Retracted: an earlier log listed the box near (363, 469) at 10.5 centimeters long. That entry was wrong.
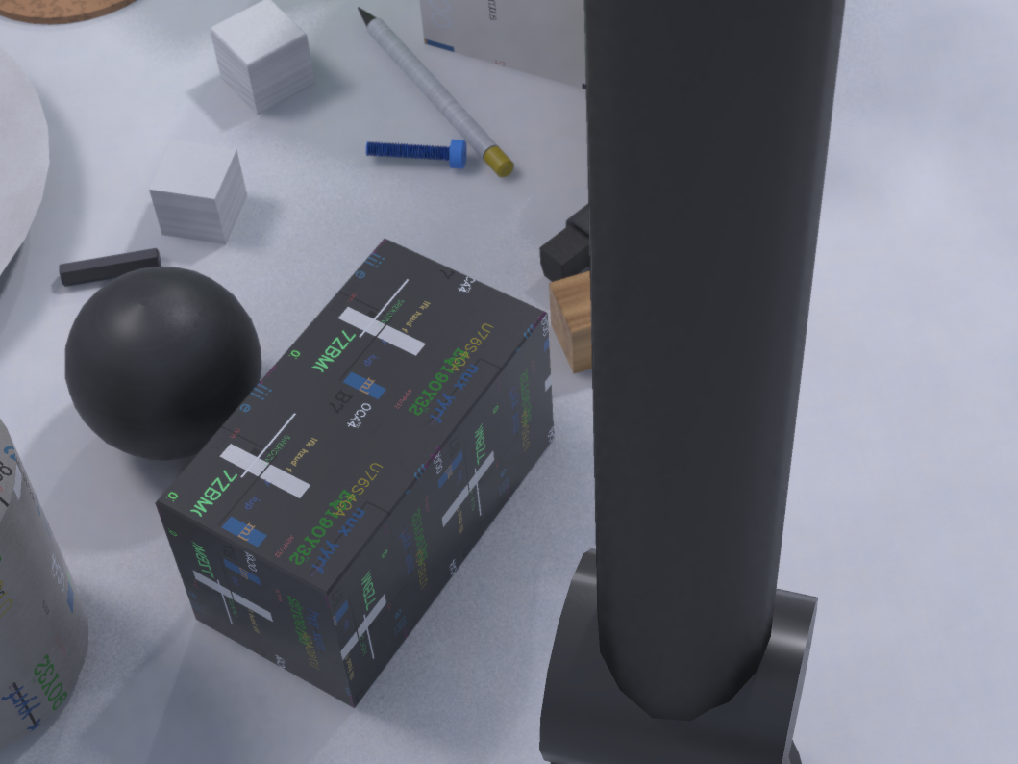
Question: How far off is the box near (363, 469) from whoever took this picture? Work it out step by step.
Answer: Actual size ≈ 14.2 cm
Edge pixels: (230, 638), (489, 287)
Apparent size = √((489 - 230)² + (638 - 287)²) = 436 px
Focal length ≈ 1940 px
Distance from the camera = focal length · actual size / apparent size = 1940 · 14.2 / 436 = 63.2 cm
